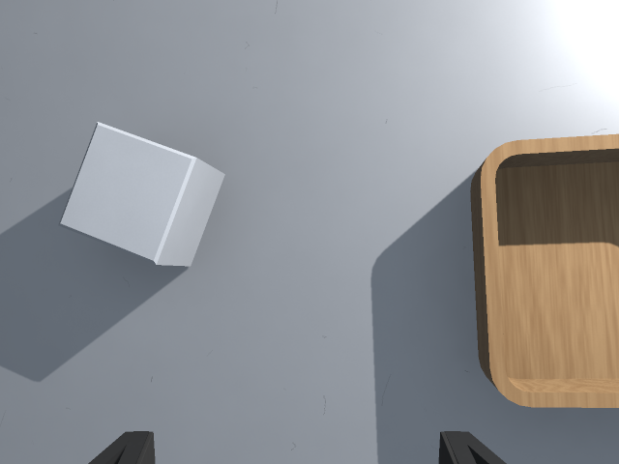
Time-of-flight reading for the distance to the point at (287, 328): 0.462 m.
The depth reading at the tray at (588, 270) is 0.434 m.
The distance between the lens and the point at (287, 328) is 0.462 m.
